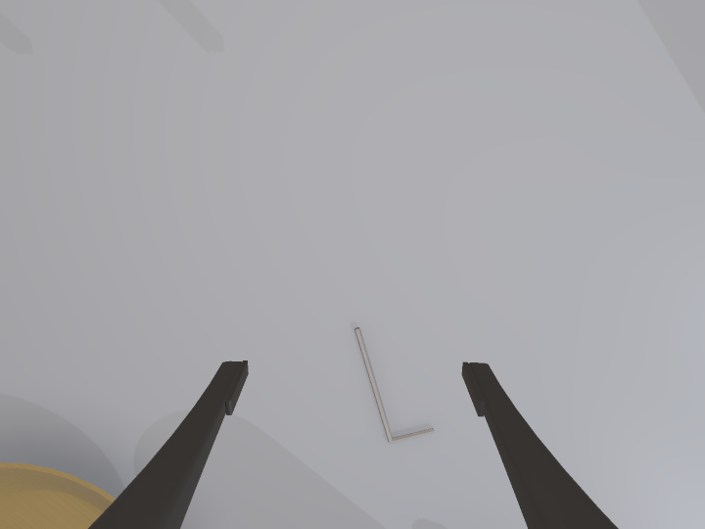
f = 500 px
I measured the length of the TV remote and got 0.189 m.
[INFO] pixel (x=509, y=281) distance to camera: 0.242 m
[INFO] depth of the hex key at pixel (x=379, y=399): 0.257 m
